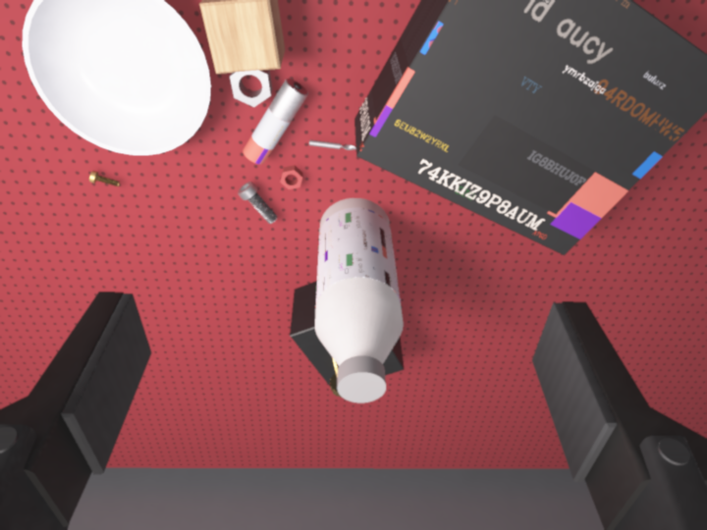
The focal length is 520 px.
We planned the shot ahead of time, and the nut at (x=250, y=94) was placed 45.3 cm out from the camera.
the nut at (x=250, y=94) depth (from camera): 45.3 cm
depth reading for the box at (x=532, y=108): 39.7 cm
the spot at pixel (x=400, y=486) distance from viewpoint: 89 cm
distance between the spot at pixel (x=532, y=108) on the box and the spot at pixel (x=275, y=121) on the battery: 21.4 cm
